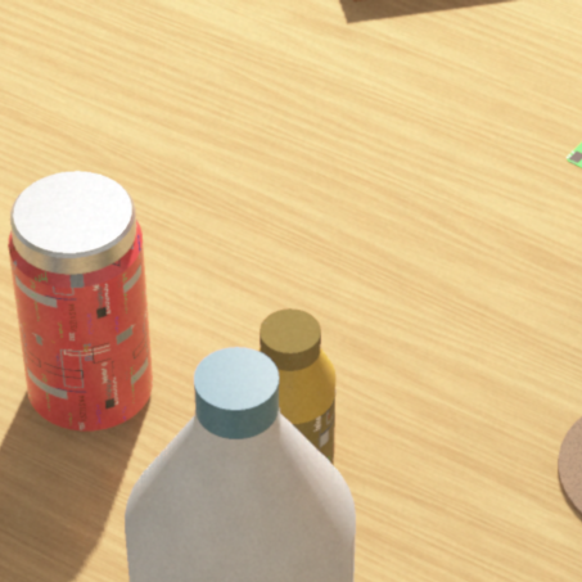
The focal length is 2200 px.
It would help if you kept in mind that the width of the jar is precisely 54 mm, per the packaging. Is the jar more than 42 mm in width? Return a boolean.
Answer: True
